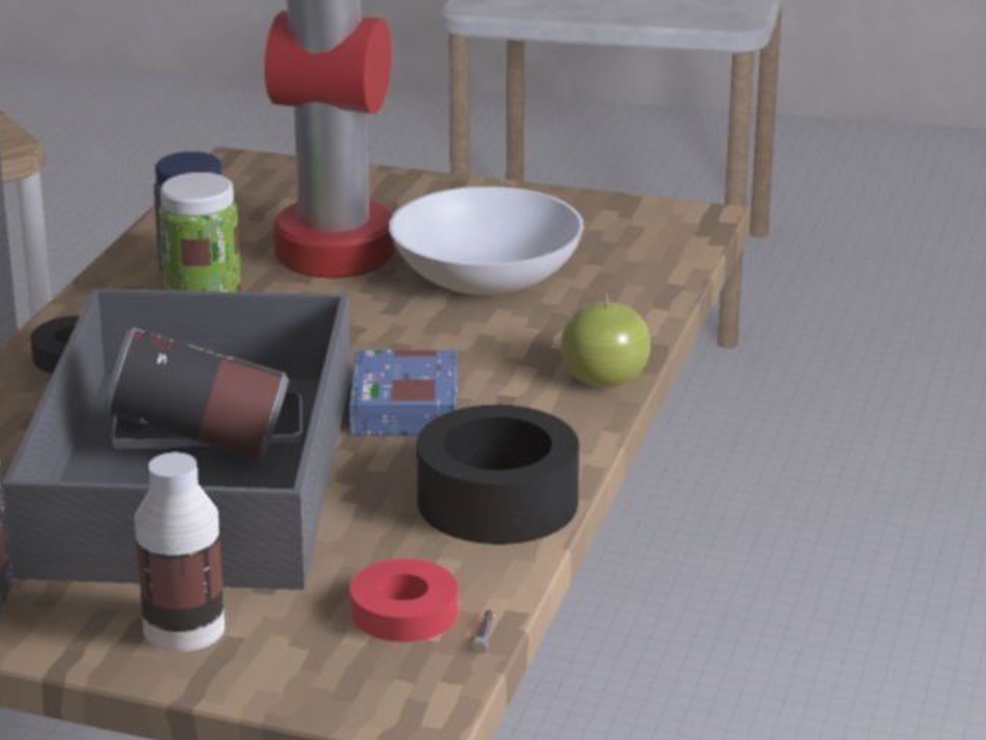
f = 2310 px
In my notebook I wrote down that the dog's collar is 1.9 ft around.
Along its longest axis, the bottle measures 0.4 ft.
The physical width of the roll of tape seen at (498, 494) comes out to 0.4 ft.
